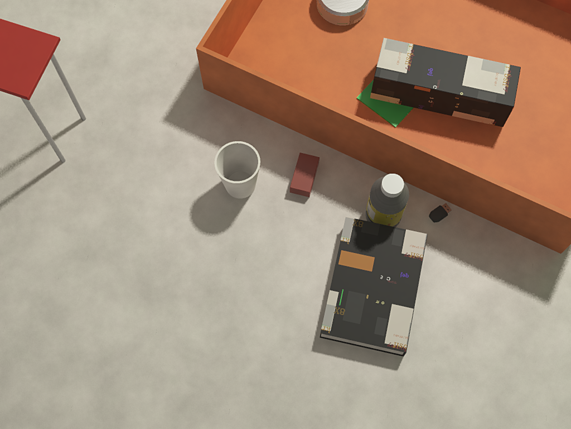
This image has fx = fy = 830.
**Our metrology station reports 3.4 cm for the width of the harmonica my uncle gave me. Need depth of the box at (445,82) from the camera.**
122.8 cm.

